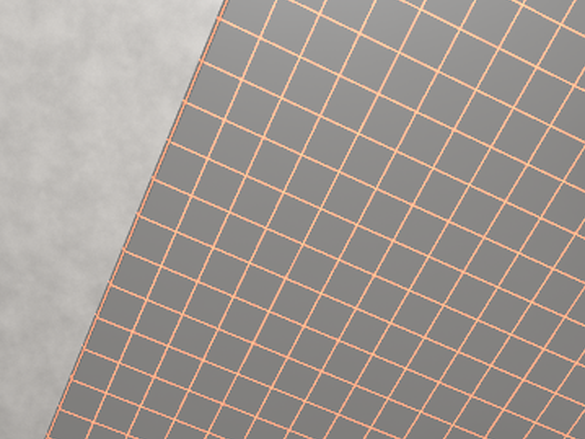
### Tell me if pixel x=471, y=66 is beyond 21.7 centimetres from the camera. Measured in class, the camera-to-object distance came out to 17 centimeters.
no

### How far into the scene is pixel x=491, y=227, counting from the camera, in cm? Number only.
18.5

